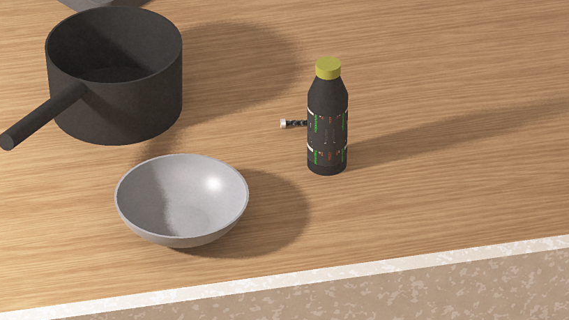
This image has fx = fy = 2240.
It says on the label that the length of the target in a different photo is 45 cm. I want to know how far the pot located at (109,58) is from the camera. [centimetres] 286 cm
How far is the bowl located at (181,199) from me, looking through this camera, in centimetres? 266 cm
